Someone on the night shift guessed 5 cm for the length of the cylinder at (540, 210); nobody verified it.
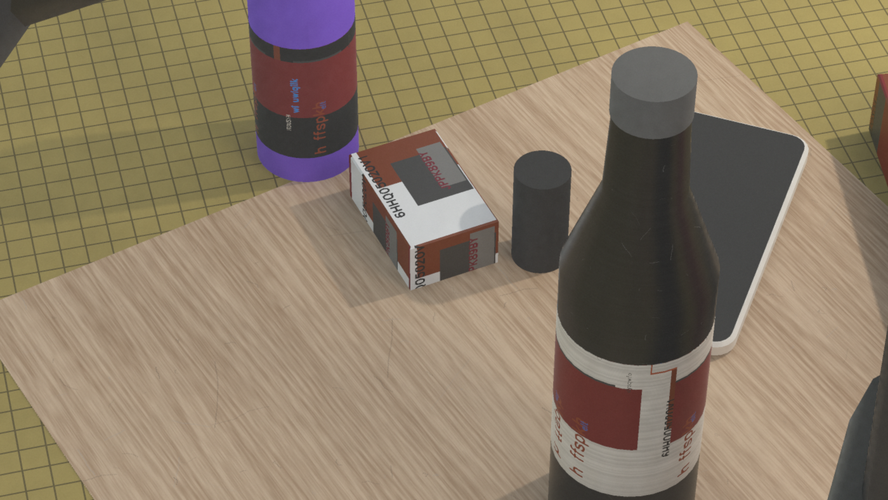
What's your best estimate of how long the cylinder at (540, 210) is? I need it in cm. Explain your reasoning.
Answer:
Distance from the camera ≈ 111.8 cm
Edges: (539, 273), (543, 150)
Size in pixels = √((543 - 539)² + (273 - 150)²) = 123 px
Focal length ≈ 2510 px
Actual size = distance from the camera × size in pixels / focal length = 111.8 × 123 / 2510 = 5.5 cm
